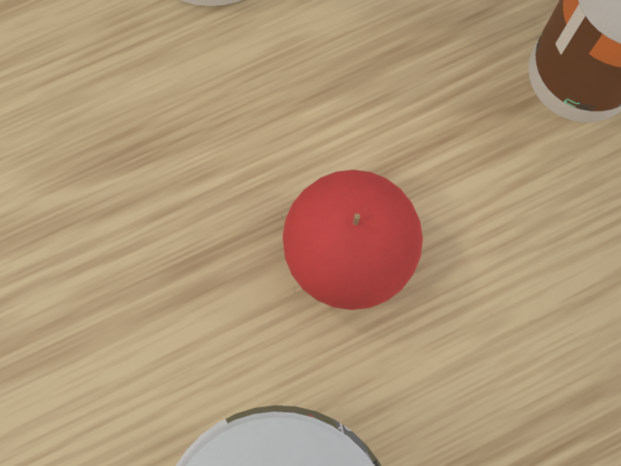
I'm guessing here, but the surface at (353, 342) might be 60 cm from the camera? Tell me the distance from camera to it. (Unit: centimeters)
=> 43 cm
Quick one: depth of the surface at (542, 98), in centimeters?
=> 46 cm
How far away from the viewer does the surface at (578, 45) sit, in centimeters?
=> 40 cm
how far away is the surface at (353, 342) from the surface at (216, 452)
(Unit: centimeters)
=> 16.6 cm
